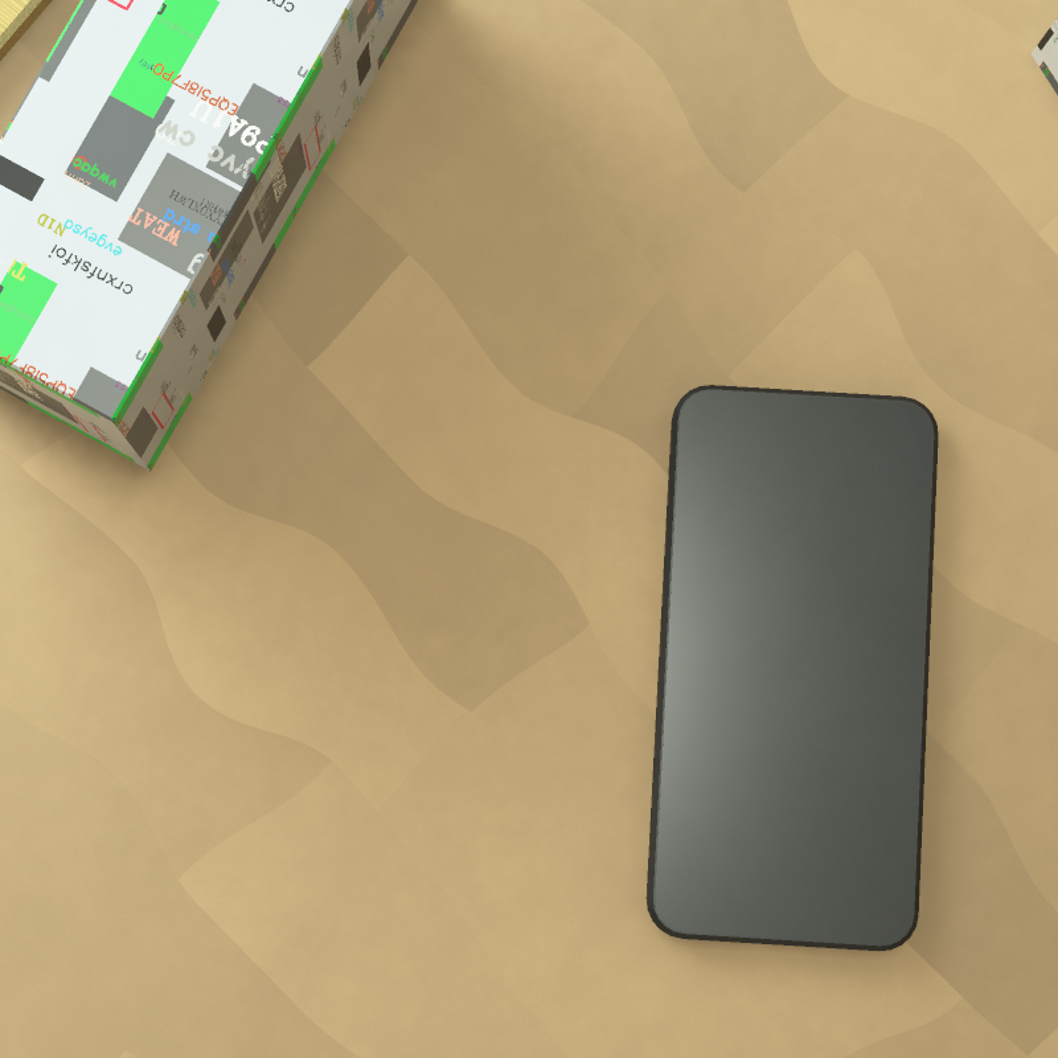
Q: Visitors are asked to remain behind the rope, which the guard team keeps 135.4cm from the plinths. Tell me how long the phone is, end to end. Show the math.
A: Depth ≈ 81.0 cm
Opposite edges: (780, 944), (809, 392)
Size in pixels = sqrt((809 - 780)^2 + (944 - 392)^2) = 553 px
Focal length ≈ 2810 px
True size = depth * size in pixels / focal length = 81.0 * 553 / 2810 = 15.9 cm
